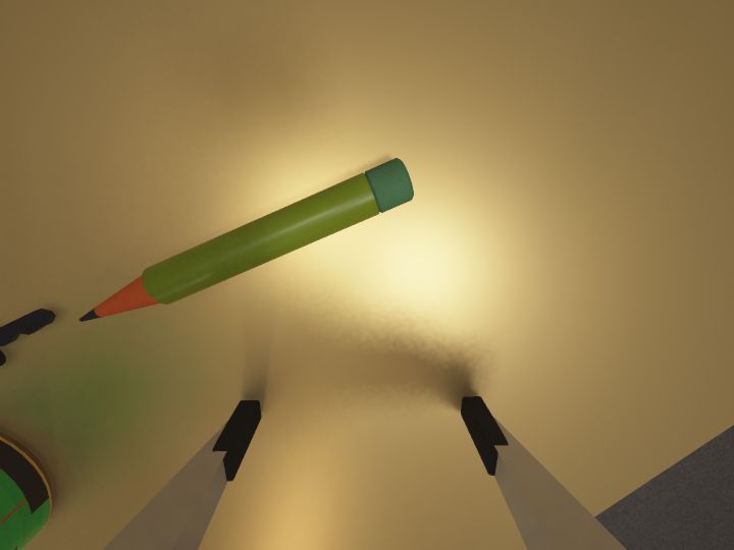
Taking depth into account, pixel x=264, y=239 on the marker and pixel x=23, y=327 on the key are 4 inches apart.
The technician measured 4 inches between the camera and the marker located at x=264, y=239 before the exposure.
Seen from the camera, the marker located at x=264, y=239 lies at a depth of 4 inches.
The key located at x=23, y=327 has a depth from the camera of 5 inches.
